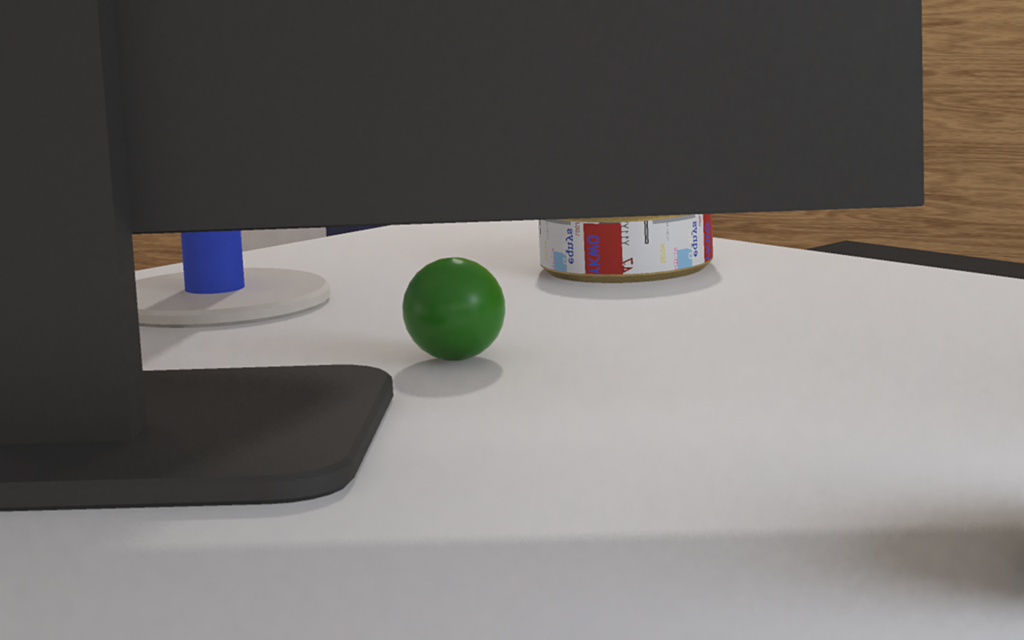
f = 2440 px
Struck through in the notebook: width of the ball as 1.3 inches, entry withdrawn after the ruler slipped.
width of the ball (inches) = 1.6
